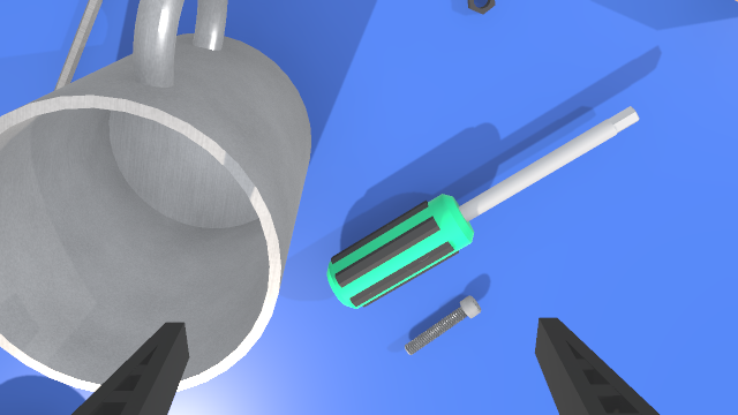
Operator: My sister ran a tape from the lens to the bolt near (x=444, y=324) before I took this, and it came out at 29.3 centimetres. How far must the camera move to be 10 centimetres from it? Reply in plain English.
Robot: That comes to 19.3 centimetres.
